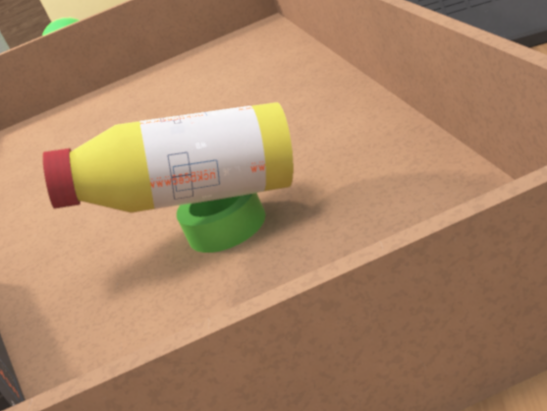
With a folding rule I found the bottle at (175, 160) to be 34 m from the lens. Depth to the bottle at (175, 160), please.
34 m can't be right. It looks like about 34.2 centimetres.
